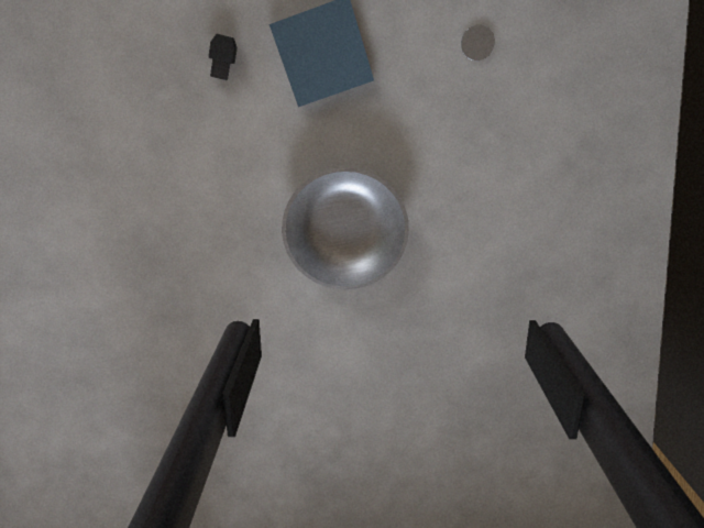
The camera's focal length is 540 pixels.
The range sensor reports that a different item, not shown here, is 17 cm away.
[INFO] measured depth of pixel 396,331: 46.5 cm.
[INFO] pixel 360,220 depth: 42.6 cm.
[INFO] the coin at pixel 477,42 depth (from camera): 38.4 cm.
